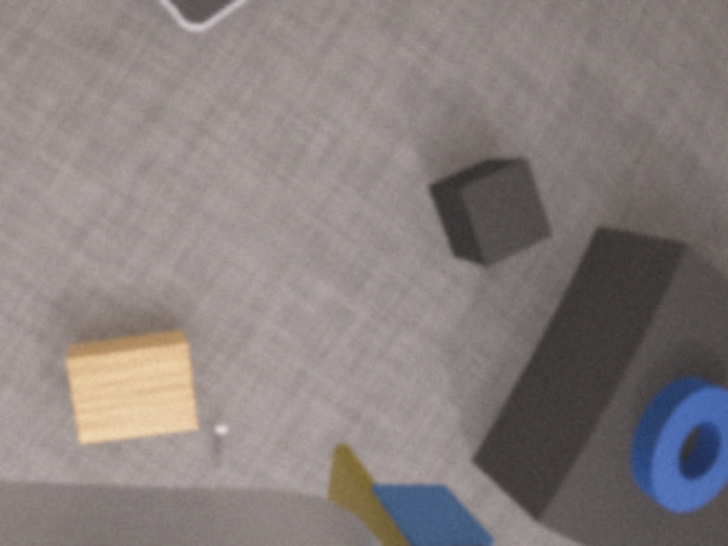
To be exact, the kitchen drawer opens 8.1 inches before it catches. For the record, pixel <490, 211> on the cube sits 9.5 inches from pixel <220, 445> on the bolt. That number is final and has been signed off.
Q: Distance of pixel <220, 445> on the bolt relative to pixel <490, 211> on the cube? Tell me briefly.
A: 9.5 inches
